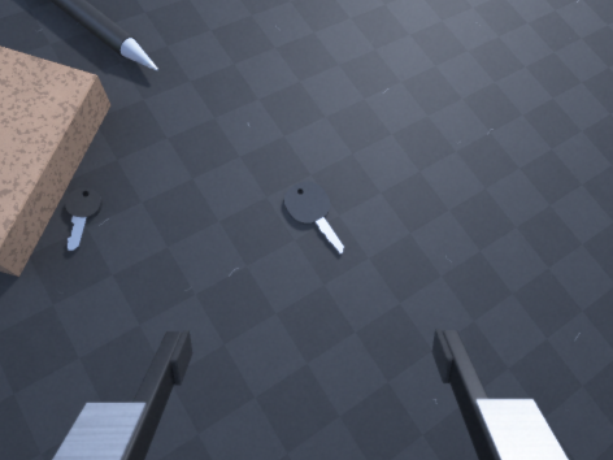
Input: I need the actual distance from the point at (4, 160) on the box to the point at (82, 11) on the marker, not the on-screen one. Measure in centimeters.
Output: 12.2 centimetres
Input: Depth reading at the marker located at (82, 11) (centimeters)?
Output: 31.1 centimetres
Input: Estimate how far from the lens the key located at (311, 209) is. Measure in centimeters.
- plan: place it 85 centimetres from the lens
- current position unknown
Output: 28.4 centimetres
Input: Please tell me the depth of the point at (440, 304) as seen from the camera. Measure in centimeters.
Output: 27.1 centimetres
